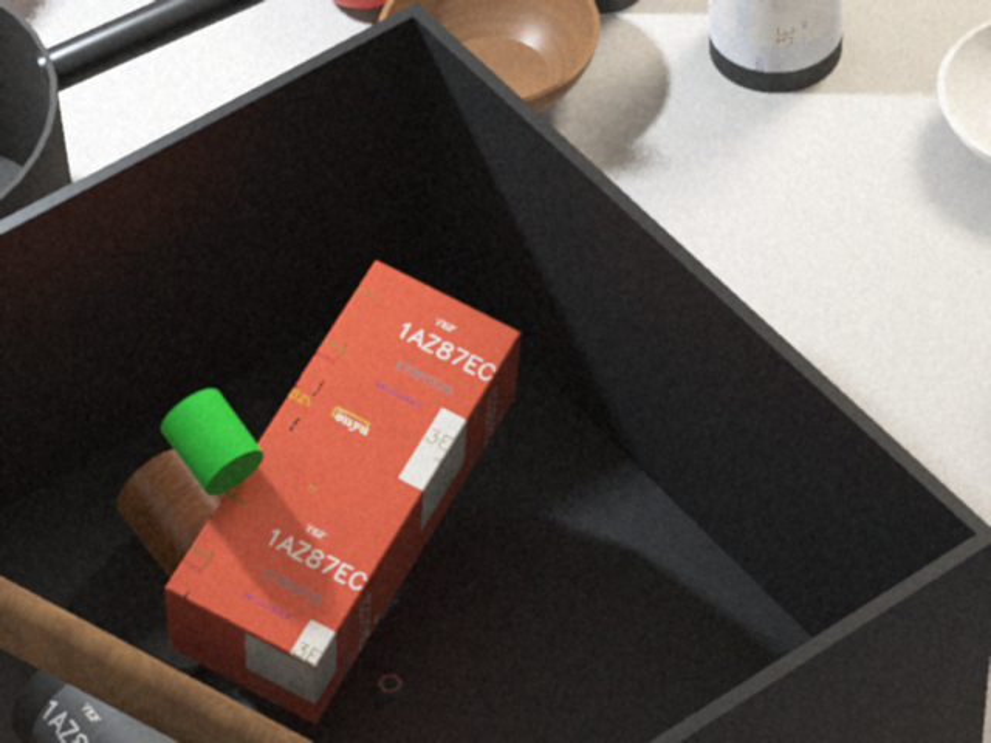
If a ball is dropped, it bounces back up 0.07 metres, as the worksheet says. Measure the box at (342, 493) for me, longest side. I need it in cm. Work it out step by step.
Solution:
Depth ≈ 158.0 cm
Edge pixels: (227, 676), (456, 302)
Span in pixels = √((456 - 227)² + (676 - 302)²) = 439 px
Focal length ≈ 3650 px
Actual span = depth × span in pixels / focal length = 158.0 × 439 / 3650 = 19.0 cm
